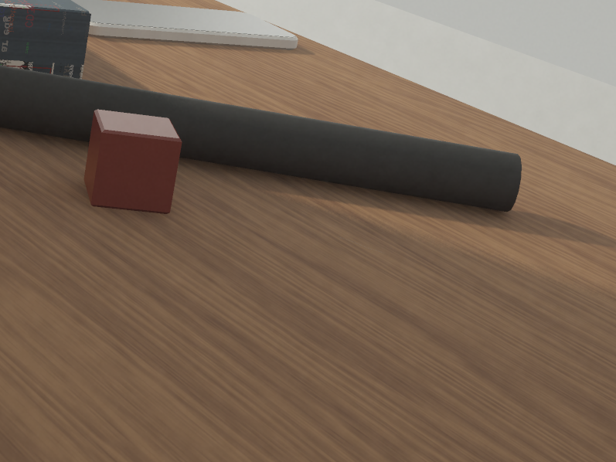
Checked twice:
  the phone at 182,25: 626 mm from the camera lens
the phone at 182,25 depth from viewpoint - 626 mm
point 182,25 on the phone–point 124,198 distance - 263 mm
